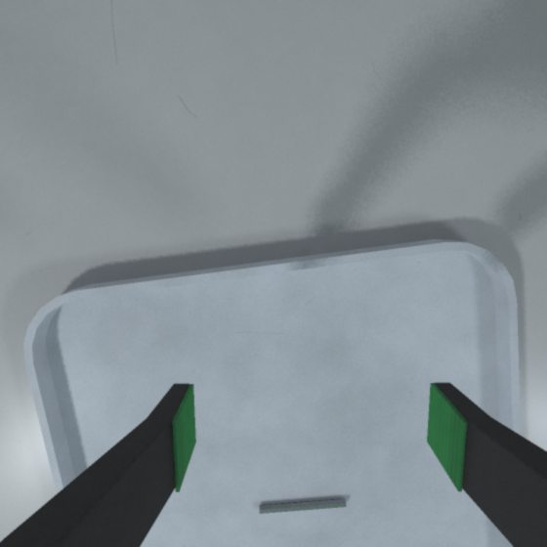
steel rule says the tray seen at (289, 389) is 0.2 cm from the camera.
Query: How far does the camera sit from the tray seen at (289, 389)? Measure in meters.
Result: 0.2 cm can't be right. It looks like about 0.2 metres.
